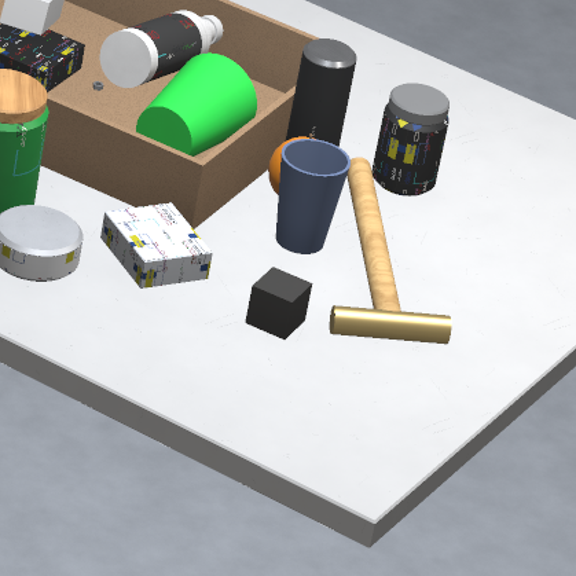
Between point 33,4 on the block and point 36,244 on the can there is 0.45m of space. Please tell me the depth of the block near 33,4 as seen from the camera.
4.64m from the camera.

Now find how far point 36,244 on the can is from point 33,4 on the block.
Using the given value, 0.45m.

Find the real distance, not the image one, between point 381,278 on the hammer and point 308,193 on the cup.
I get 0.12m.

